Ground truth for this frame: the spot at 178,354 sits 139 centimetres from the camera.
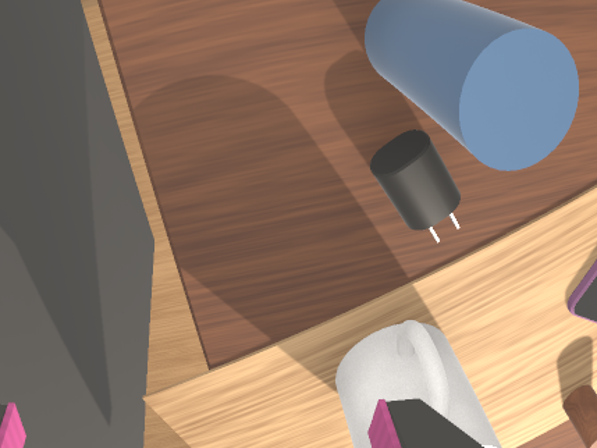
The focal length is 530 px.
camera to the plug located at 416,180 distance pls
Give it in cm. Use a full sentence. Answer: The range from the camera to the plug located at 416,180 is 23.9 centimetres.
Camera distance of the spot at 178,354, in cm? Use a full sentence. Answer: The camera sees the spot at 178,354 at a depth of 139 centimetres.
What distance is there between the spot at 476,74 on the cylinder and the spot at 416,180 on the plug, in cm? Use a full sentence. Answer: The straight-line distance between the spot at 476,74 on the cylinder and the spot at 416,180 on the plug is 9.4 centimetres.
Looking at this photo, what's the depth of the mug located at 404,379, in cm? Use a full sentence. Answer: Measured from the camera, the mug located at 404,379 is 28.3 centimetres away.
